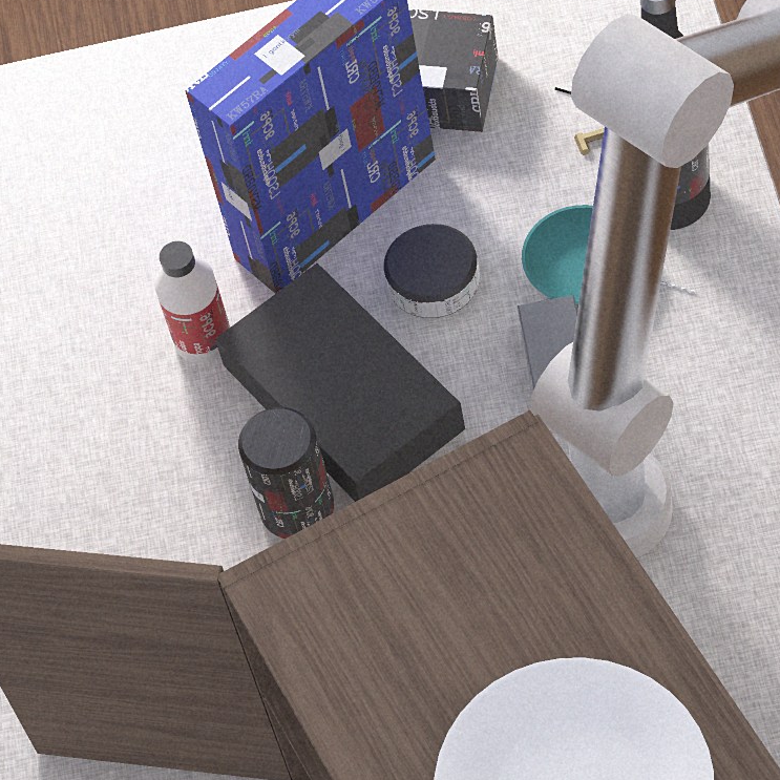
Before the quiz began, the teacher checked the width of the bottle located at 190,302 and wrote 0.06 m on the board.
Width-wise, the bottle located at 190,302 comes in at 0.06 m.
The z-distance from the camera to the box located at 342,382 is 2.79 m.
